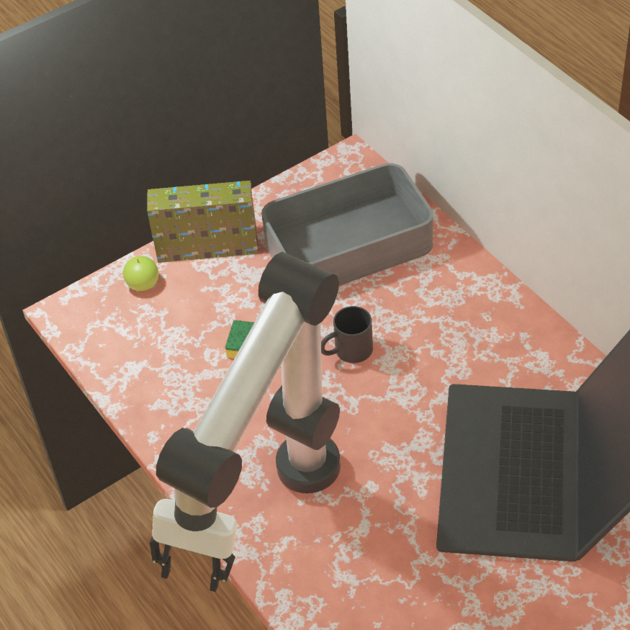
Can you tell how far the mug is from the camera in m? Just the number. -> 2.66
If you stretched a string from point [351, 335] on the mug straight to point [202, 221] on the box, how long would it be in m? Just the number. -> 0.4
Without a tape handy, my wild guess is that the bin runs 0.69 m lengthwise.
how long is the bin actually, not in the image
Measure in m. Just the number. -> 0.33
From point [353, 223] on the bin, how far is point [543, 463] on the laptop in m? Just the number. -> 0.7
